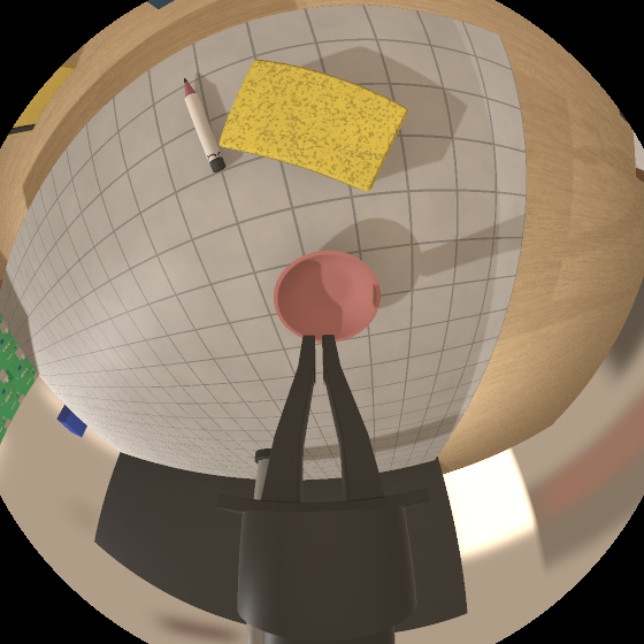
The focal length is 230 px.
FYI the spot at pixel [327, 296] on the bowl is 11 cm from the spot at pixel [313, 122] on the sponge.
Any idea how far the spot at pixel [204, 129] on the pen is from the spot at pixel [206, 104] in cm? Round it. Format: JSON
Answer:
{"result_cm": 2}
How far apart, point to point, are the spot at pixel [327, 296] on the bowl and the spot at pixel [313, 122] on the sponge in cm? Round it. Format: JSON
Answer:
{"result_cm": 11}
